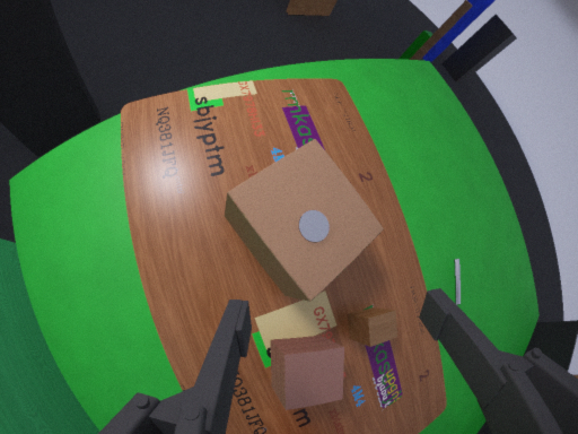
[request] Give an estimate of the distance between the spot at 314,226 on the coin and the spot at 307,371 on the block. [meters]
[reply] I'd say 0.122 m.
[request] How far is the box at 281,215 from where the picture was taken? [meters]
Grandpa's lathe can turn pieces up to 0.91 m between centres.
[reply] 0.183 m from the camera.
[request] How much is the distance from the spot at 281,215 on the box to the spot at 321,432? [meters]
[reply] Just about 0.262 m.
